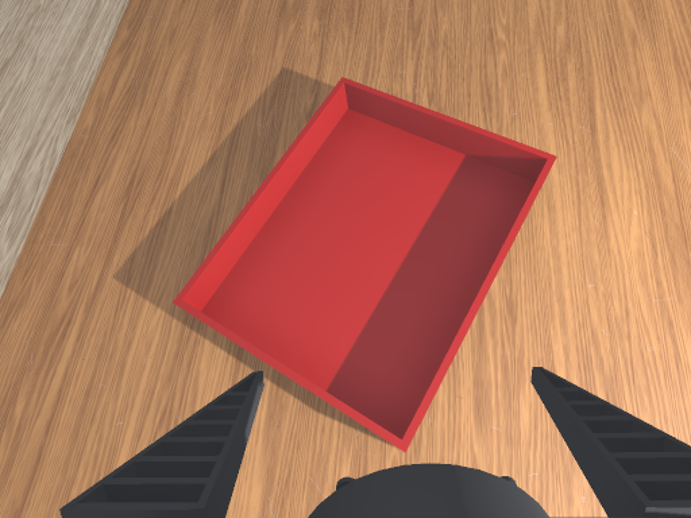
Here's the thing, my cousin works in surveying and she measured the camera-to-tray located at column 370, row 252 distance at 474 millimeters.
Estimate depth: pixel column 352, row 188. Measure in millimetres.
509 millimeters.
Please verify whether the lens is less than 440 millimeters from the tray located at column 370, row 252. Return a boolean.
False
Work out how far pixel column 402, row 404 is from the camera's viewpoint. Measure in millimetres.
409 millimeters.
